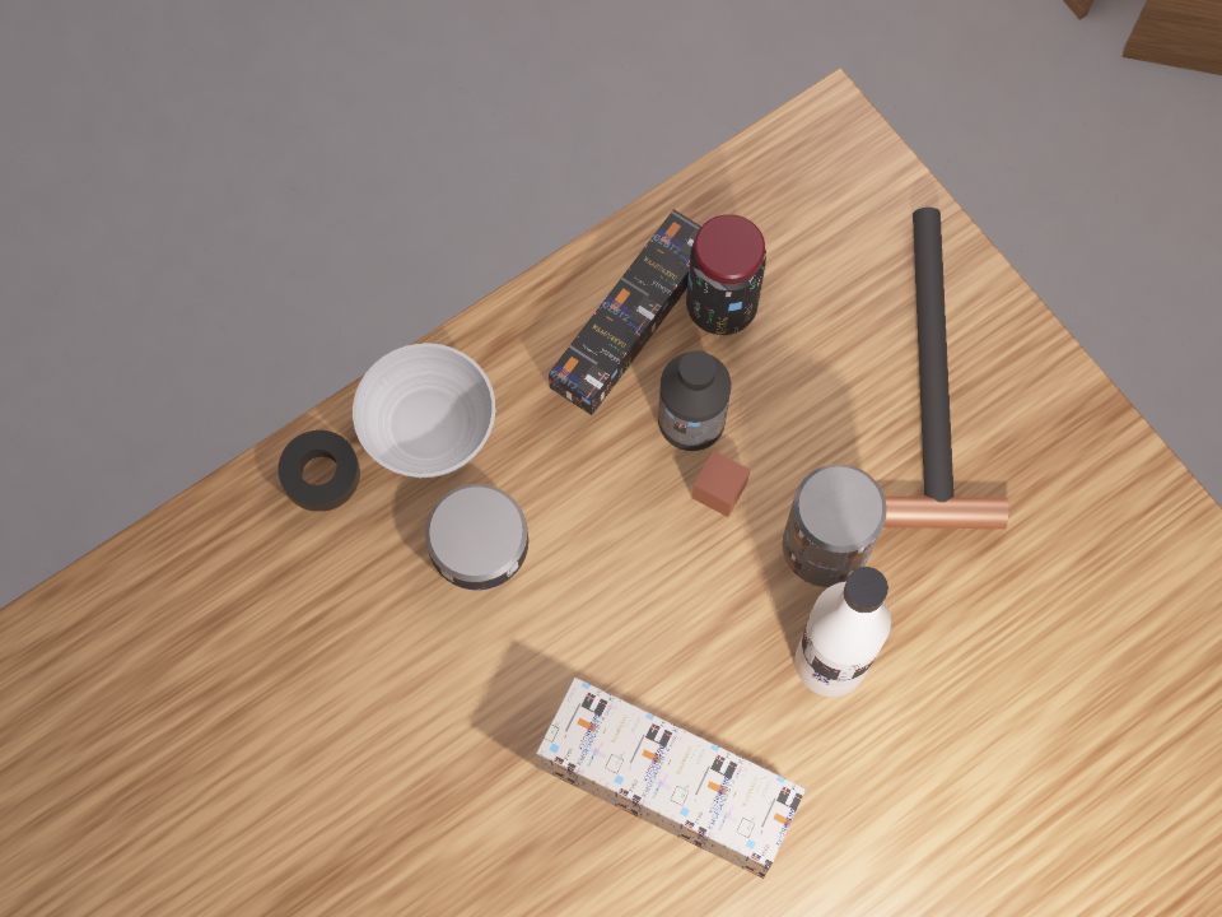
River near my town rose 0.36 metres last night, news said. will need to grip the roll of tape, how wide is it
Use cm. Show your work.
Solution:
Distance: about 157.9 cm
Endpoints: (283, 488), (354, 453)
Apparent size = sqrt((354 - 283)^2 + (488 - 453)^2) = 79 px
Focal length: about 1860 px
Physical size = distance * apparent size / focal length = 157.9 * 79 / 1860 = 6.7 cm
